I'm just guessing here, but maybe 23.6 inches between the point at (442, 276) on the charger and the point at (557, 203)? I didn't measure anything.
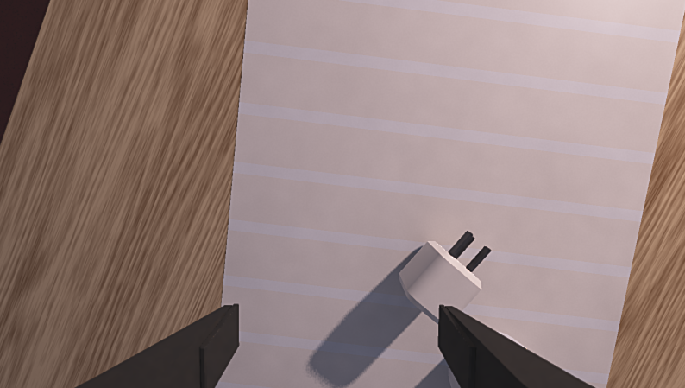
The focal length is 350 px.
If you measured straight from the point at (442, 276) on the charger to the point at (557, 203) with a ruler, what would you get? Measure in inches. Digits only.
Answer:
3.6
